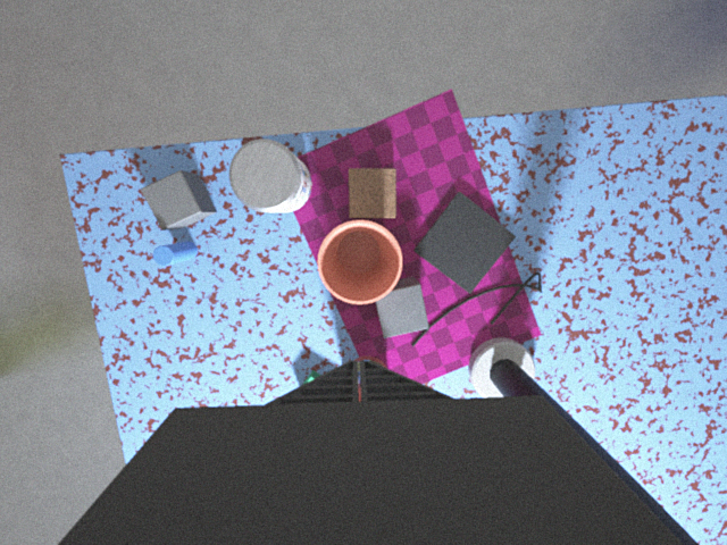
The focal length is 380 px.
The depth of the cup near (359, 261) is 50.8 centimeters.
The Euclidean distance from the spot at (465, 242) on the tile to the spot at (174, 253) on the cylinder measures 36.3 centimeters.
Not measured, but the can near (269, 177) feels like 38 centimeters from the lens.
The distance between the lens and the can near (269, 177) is 38.5 centimeters.
